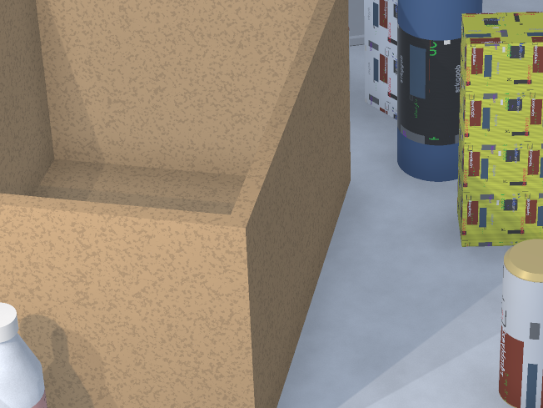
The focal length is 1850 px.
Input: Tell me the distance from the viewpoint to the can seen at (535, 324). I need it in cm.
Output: 140 cm
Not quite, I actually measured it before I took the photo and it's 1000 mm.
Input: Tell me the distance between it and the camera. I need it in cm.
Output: 100 cm
